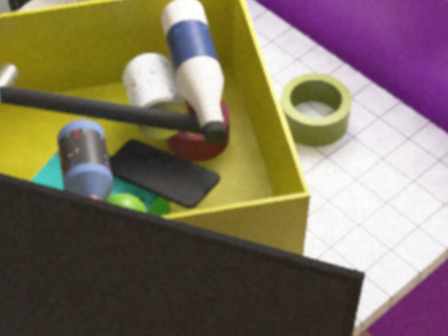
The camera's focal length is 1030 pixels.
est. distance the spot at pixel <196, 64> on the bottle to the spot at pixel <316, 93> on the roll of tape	0.26 m
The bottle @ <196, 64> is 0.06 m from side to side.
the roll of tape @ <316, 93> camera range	1.58 m
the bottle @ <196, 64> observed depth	1.4 m
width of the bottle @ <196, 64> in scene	0.06 m
